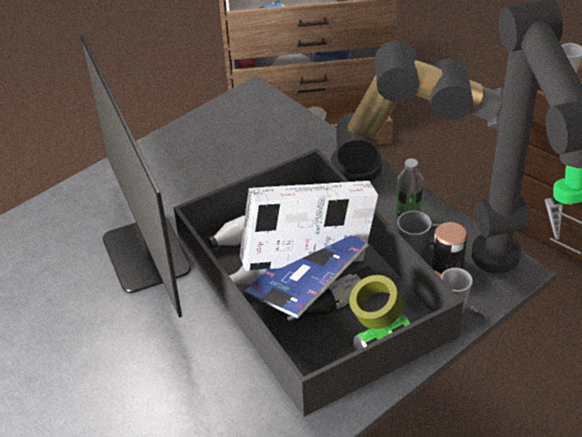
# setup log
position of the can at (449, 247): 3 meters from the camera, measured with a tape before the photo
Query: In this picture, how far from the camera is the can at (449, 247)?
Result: 3 meters
